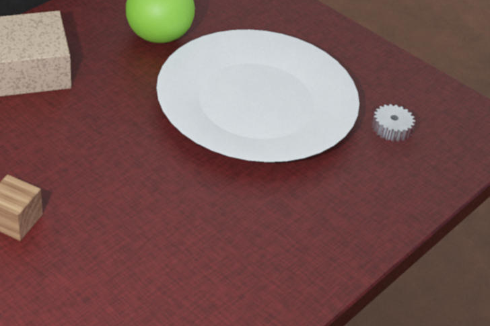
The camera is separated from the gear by 950mm.
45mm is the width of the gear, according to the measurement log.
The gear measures 45mm across.
